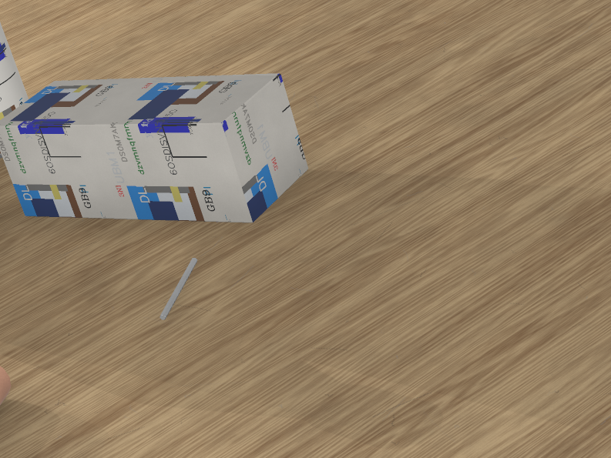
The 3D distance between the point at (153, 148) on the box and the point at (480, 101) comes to 22.7 cm.
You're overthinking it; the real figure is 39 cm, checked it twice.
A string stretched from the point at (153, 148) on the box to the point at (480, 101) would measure 39 cm.
